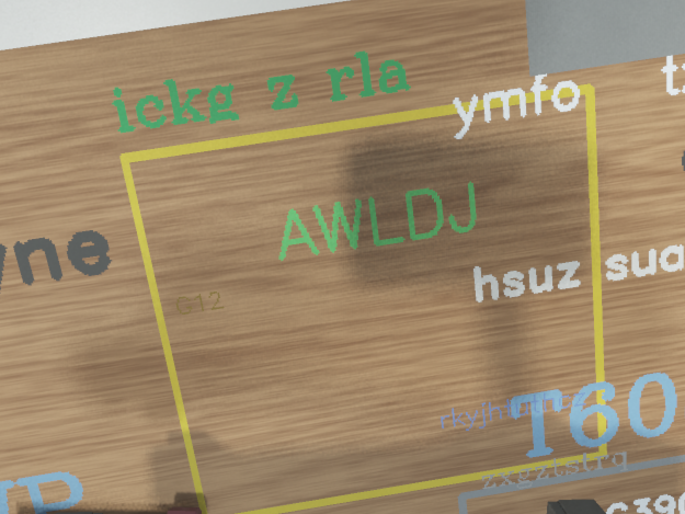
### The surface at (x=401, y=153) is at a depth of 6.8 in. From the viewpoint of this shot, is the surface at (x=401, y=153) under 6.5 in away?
No.

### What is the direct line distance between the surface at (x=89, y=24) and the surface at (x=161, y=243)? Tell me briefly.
Straight line: 2.7 in.

